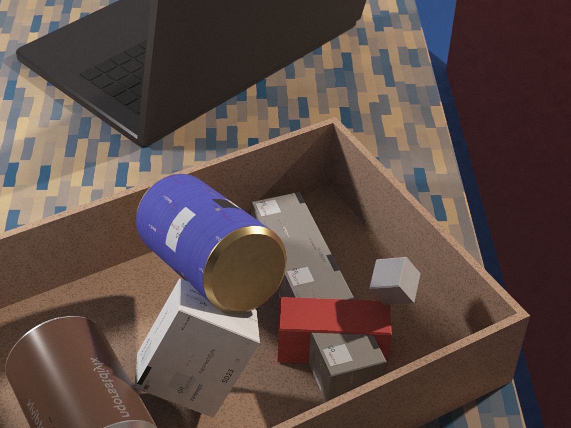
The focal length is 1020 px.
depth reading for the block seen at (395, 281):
29 inches
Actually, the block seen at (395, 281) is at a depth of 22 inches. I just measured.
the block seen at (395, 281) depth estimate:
22 inches
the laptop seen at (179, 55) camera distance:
27 inches
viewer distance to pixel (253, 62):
30 inches
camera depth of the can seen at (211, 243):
20 inches
